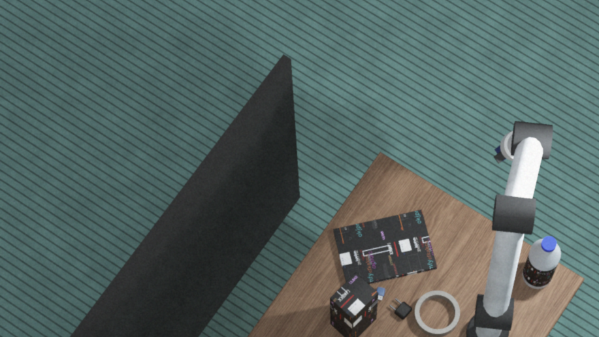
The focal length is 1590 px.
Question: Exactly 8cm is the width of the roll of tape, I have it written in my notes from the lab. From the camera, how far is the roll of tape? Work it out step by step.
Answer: Physical span = 8.0 cm (from the question)
Edge pixels: (414, 313), (459, 313)
Span in the image = 459 − 414 = 45 px
Distance = focal length × physical span / span in the image = 1590 × 8.0 / 45 = 282.7 cm
